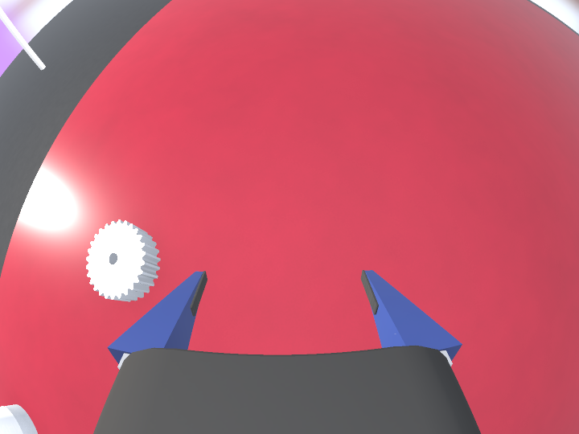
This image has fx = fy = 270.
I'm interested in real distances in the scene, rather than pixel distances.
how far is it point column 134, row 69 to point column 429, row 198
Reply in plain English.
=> About 10.4 inches.
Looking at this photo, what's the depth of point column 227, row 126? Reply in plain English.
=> I'd estimate 6.4 inches.
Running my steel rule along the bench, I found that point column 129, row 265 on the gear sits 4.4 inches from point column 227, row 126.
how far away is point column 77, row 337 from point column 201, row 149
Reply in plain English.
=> It comes to 6.3 inches.
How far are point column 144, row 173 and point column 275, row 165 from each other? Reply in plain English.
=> It comes to 3.7 inches.
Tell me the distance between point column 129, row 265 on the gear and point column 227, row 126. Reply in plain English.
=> Based on your figure, 4.4 inches.
